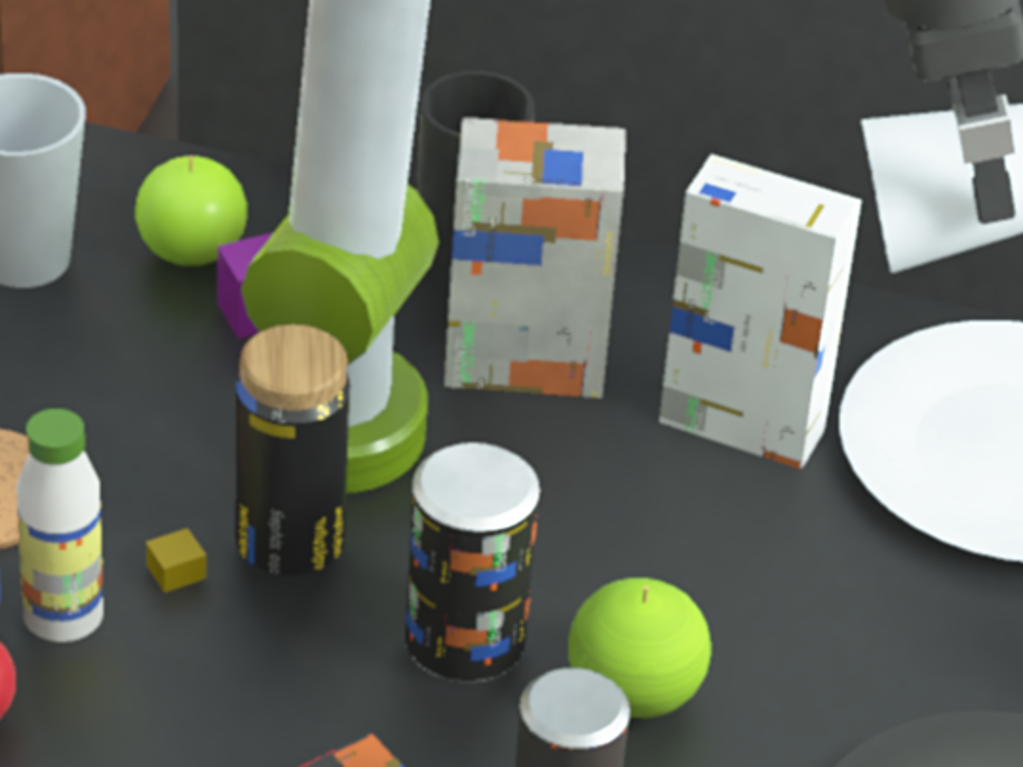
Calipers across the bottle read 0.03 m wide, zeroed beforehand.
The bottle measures 0.03 m across.
